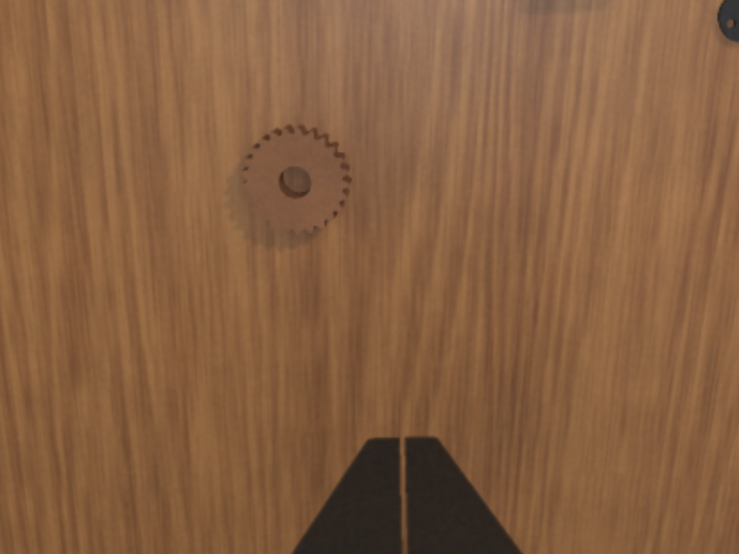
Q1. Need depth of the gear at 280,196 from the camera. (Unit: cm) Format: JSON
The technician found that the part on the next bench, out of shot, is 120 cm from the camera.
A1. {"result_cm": 41.3}

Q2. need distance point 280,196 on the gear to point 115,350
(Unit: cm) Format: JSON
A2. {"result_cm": 12.7}

